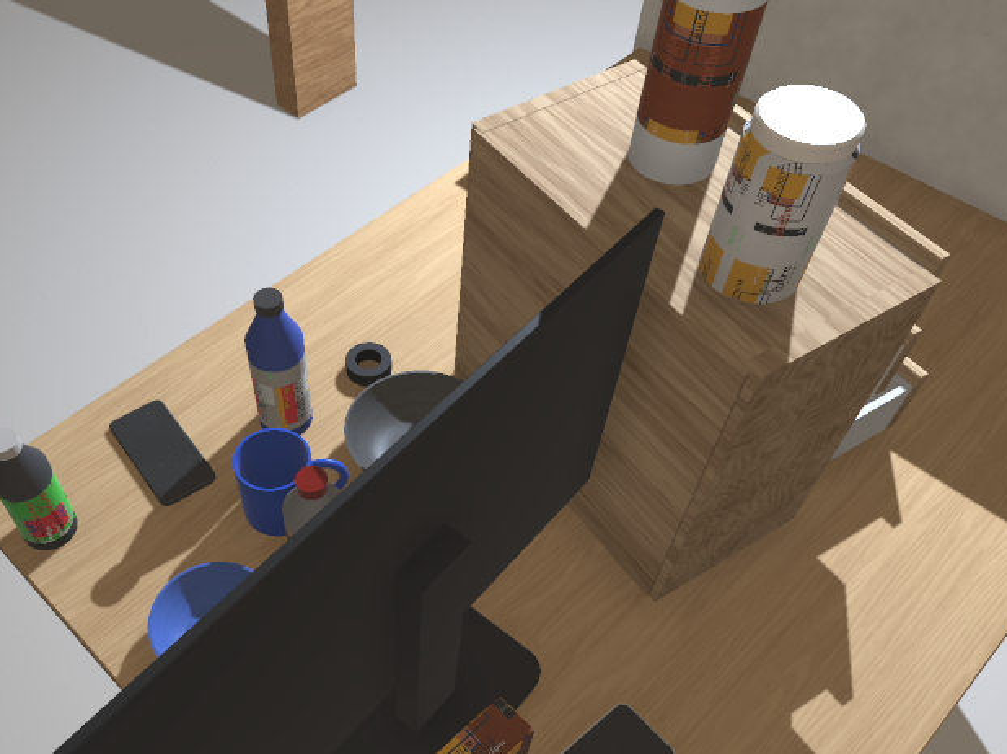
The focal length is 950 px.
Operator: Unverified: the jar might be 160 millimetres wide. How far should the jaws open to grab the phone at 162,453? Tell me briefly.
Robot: Maybe 68 millimetres.
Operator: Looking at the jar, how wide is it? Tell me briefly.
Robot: Around 76 millimetres, I'd say.
